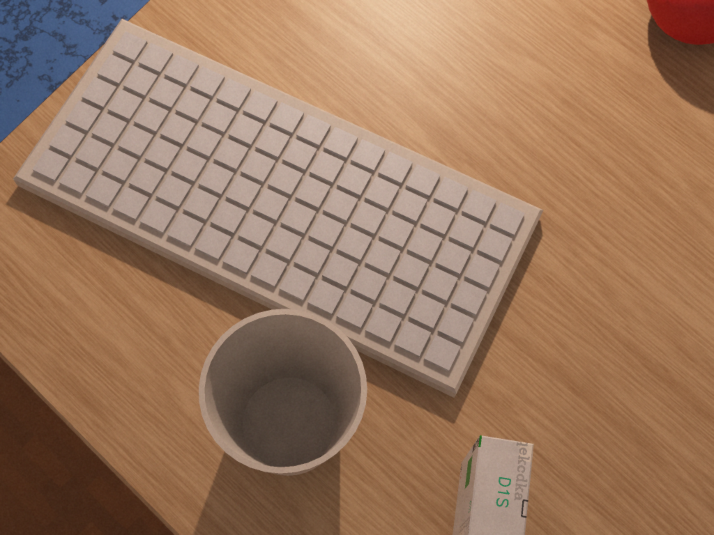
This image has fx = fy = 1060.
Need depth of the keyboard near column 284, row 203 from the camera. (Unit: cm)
Approximately 64.6 centimetres
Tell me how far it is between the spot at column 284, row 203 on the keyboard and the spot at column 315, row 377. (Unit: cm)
Approximately 11.1 centimetres
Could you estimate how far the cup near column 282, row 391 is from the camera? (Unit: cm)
Approximately 61.9 centimetres
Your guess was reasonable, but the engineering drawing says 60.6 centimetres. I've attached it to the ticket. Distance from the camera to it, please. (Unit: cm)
60.6 centimetres
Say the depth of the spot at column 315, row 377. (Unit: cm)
Approximately 59.8 centimetres
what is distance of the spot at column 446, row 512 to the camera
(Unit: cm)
Approximately 58.8 centimetres
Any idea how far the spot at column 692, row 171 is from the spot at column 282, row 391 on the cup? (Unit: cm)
Approximately 29.1 centimetres
